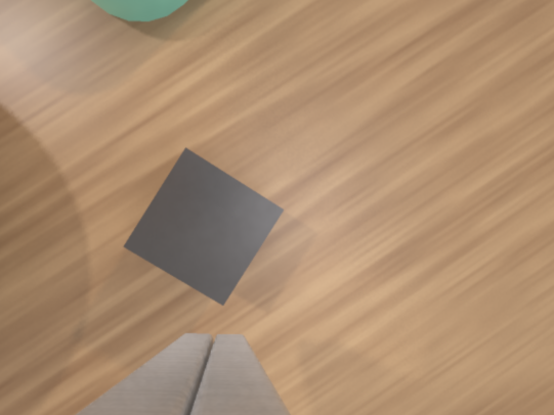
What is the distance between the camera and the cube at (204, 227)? 0.137m
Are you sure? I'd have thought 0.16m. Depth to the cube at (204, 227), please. 0.137m
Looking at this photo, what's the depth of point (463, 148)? 0.178m
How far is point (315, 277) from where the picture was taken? 0.175m
